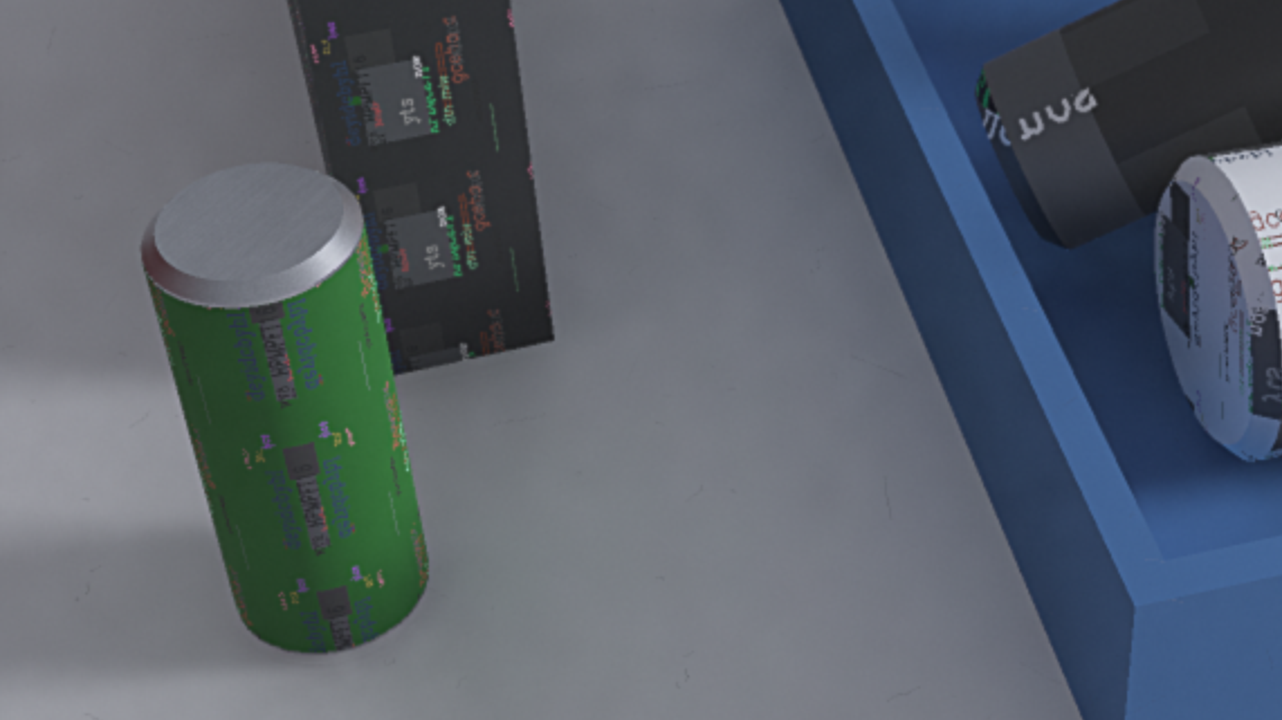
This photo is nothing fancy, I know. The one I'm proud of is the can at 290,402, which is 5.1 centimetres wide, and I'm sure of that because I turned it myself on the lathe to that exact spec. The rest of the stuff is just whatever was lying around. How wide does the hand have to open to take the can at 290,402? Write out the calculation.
Actual size = 5.1 cm (given)
No estimate is needed, so the answer is 5.1 cm.
